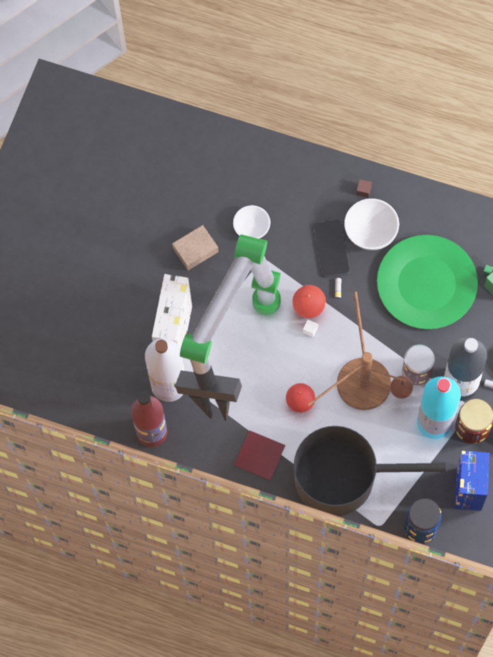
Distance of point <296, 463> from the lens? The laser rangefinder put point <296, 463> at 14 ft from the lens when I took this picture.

The answer is 14 ft.

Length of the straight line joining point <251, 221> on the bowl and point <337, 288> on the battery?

It comes to 0.8 ft.

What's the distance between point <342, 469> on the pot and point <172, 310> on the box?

It comes to 1.7 ft.

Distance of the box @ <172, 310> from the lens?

It's 13.9 ft away.

